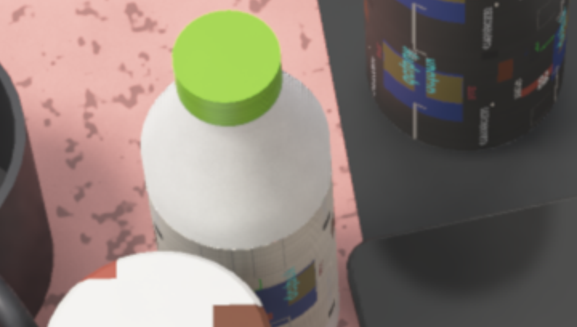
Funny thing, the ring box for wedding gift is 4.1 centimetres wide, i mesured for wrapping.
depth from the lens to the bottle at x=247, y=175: 82 centimetres
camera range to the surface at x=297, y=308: 89 centimetres
